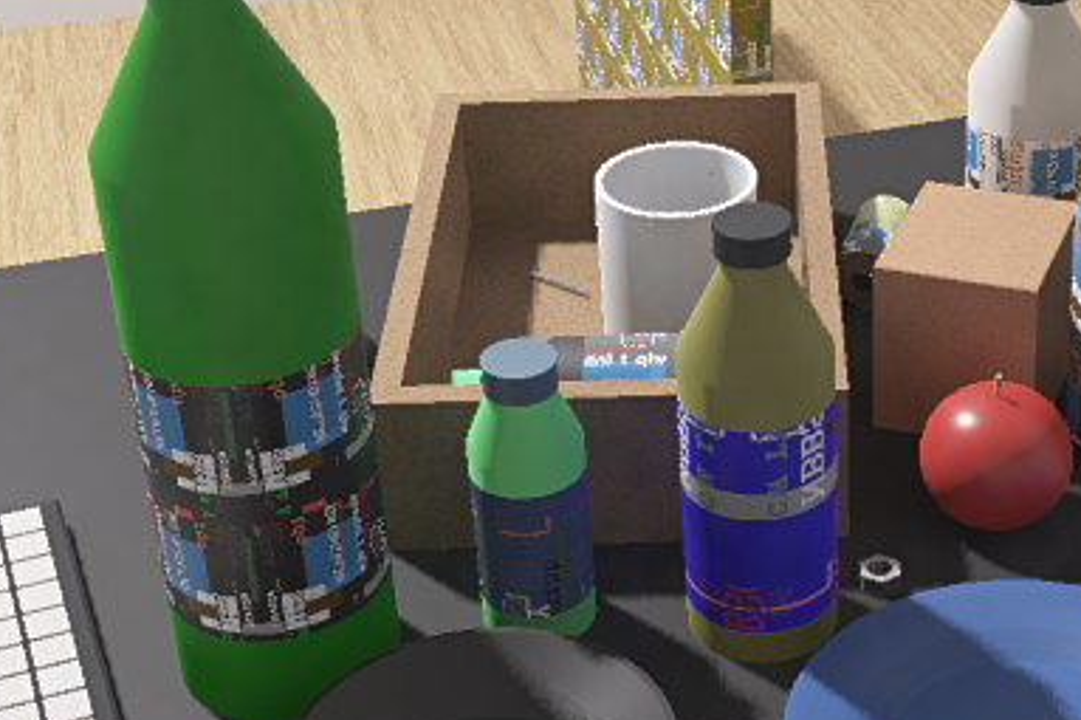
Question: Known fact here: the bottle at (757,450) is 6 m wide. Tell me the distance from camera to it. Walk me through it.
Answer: 6 m can't be right, so I'll go by the picture.
Actual span ≈ 5.9 cm
Endpoints: (680, 433), (832, 430)
Span in pixels = √((832 − 680)² + (433 − 430)²) = 152 px
Focal length ≈ 2370 px
Distance from the camera = focal length × actual span / span in pixels = 2370 × 5.9 / 152 = 92.0 cm
